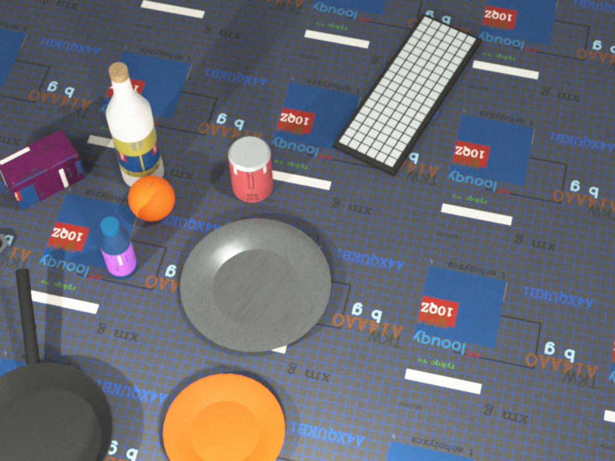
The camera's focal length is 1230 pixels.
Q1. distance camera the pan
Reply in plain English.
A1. The camera is 6.6 ft from the pan.

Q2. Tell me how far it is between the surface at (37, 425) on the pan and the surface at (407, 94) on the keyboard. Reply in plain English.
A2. Looks like 3 ft.

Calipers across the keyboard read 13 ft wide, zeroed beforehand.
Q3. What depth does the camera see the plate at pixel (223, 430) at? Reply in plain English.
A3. About 6.6 ft.

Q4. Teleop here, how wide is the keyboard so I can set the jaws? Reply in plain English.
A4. It looks closer to 0.4 ft, so I'd double-check that 13 ft.

